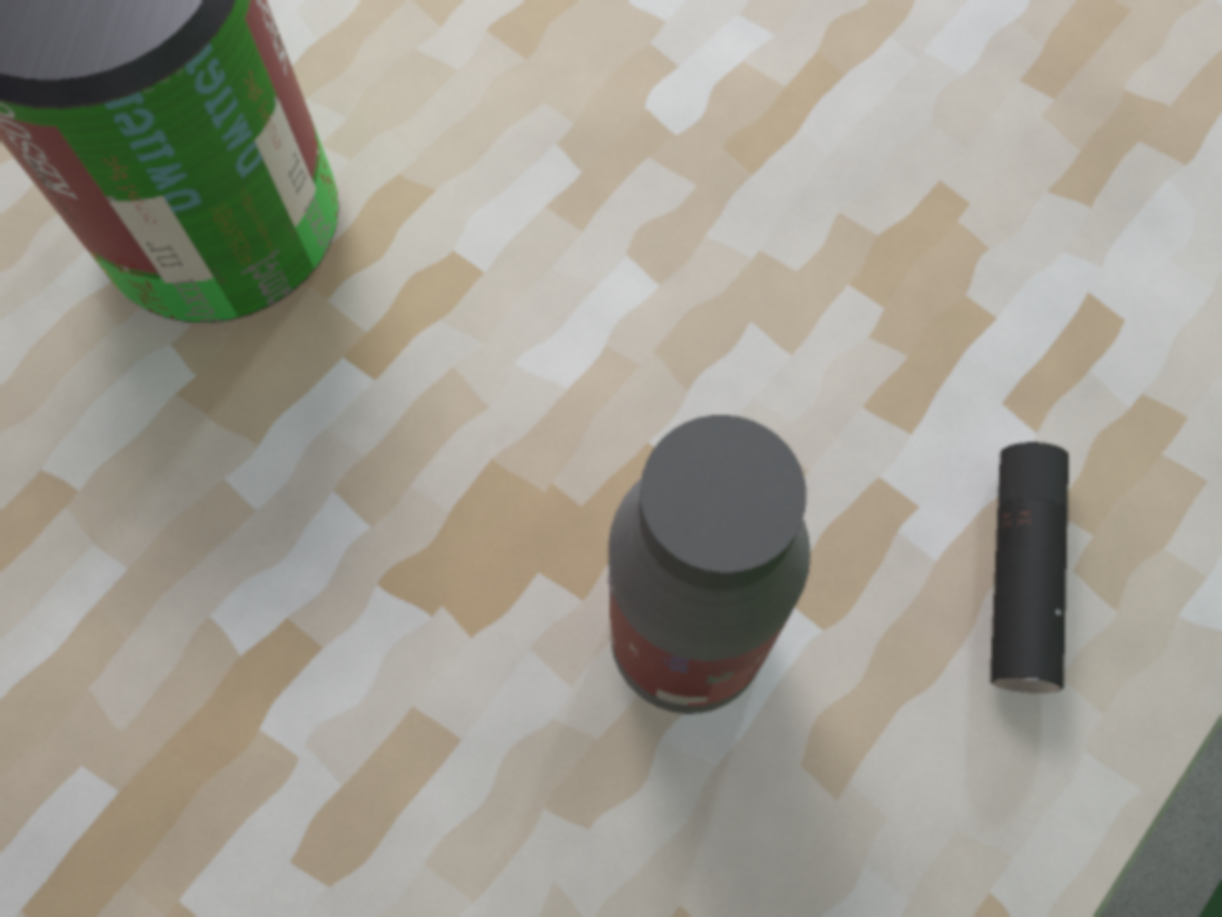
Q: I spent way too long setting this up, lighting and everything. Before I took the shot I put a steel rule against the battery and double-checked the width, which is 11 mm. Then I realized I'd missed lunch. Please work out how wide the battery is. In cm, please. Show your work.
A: Actual span = 1.1 cm (as stated)
There's nothing to calculate: the width is 1.1 cm.
